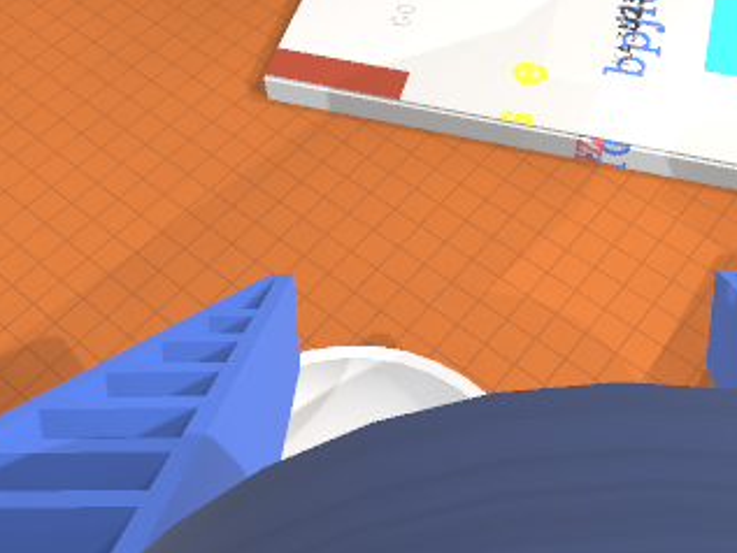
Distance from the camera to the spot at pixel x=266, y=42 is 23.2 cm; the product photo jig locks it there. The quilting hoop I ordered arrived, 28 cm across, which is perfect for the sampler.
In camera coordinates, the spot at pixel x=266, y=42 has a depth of 23.2 cm.
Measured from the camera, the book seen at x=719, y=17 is 21.6 cm away.
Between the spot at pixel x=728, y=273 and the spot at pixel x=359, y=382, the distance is 7.3 cm.
